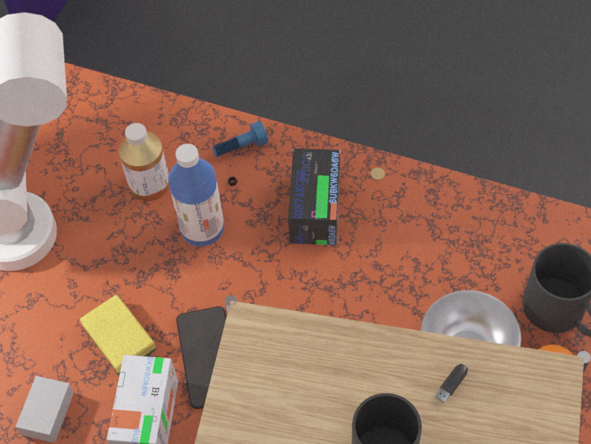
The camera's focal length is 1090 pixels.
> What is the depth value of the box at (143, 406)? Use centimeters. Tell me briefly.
The box at (143, 406) has a depth from the camera of 140 centimeters.
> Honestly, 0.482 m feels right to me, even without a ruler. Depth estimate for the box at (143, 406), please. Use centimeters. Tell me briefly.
Seen from the camera, the box at (143, 406) lies at a depth of 140 centimeters.
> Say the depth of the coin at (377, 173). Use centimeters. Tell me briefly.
The depth of the coin at (377, 173) is 166.4 centimeters.
